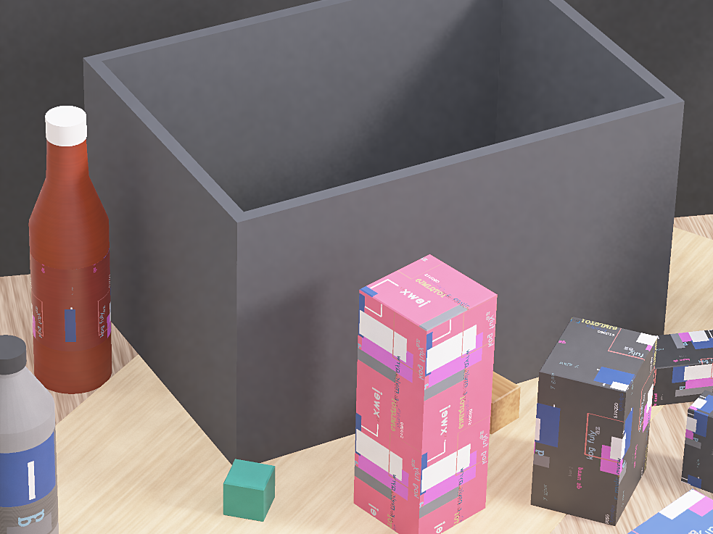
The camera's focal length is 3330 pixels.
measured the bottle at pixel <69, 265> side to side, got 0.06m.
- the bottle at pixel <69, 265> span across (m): 0.06
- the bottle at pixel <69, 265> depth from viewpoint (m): 2.53
